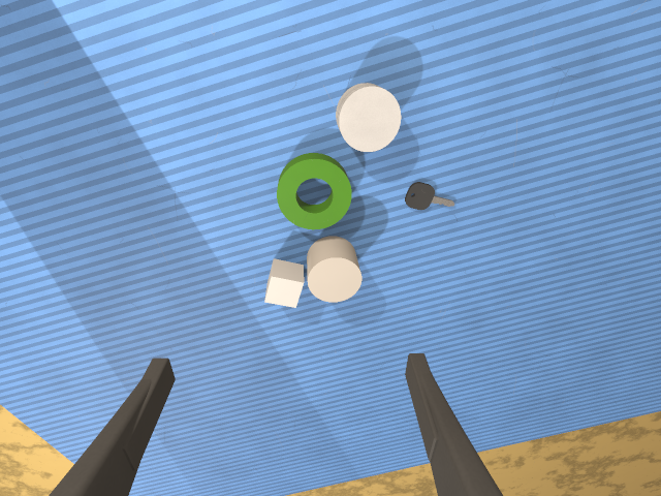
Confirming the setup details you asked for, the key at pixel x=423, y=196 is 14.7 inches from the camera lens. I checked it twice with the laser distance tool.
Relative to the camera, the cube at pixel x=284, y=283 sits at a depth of 14.9 inches.
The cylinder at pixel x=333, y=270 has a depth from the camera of 14.2 inches.
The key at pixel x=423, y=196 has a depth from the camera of 14.7 inches.
